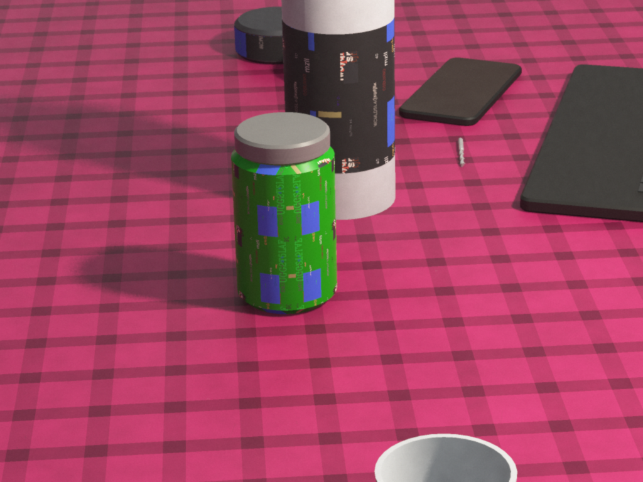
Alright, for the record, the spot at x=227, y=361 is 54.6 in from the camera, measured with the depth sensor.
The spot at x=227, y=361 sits 54.6 in from the camera.
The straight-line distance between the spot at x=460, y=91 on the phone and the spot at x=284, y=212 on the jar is 20.8 in.
